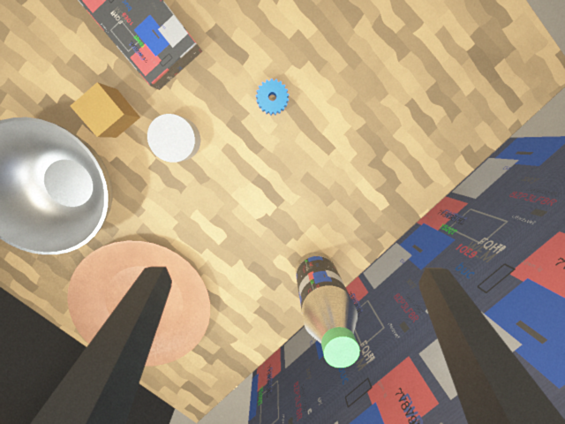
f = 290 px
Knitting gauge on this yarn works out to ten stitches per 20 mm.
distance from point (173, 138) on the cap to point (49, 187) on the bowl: 175 mm
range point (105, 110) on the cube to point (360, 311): 488 mm
